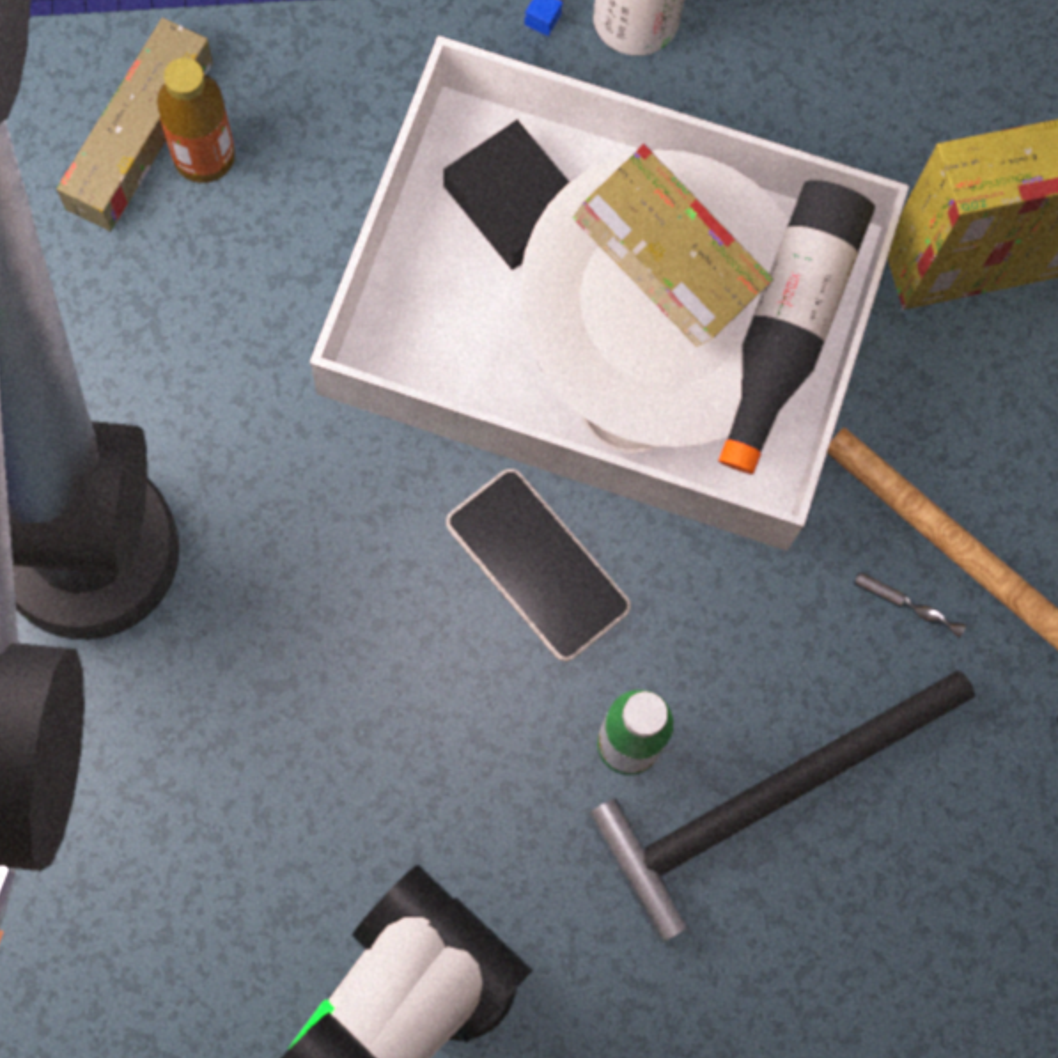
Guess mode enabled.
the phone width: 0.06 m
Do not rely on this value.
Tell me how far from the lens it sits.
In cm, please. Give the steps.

True size ≈ 7.1 cm
Opposite edges: (504, 593), (571, 536)
Size in pixels = sqrt((571 - 504)^2 + (593 - 536)^2) = 88 px
Focal length ≈ 1990 px
Distance from the camera = focal length * true size / size in pixels = 1990 * 7.1 / 88 = 160.6 cm
